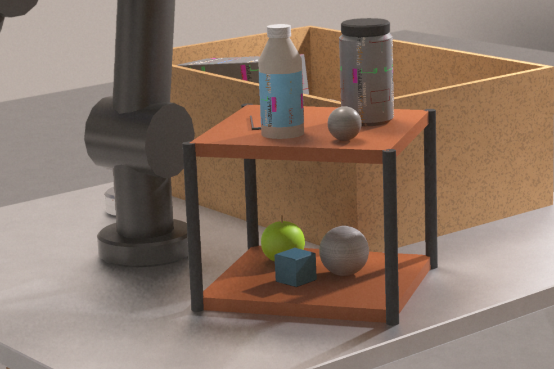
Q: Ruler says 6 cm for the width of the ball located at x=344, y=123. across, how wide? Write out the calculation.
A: Actual size = 6.0 cm, as given
There's nothing to calculate: the width is 6.0 cm.
